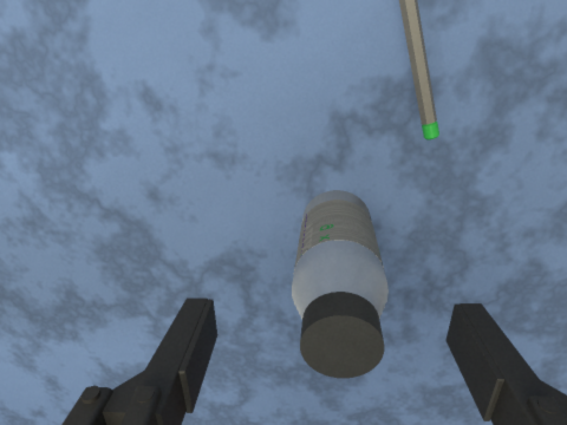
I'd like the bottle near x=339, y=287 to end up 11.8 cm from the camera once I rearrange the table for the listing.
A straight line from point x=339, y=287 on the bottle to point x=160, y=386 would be 6.8 cm long.
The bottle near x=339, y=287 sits 13.2 cm from the camera.
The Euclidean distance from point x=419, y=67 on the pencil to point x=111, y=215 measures 20.4 cm.
